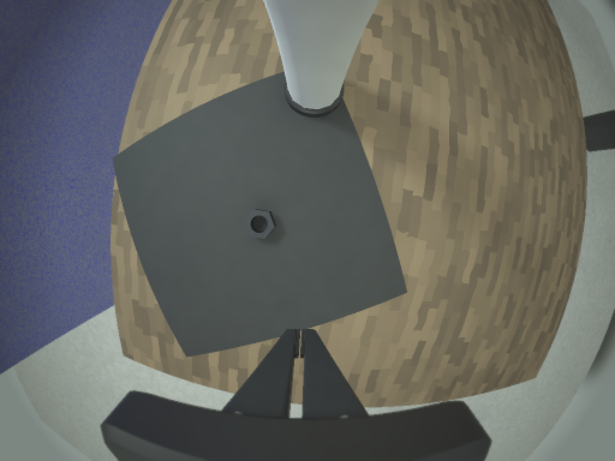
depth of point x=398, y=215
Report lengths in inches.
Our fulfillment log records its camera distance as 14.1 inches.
14.1 inches.

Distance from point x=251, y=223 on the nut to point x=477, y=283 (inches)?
~16.2 inches.

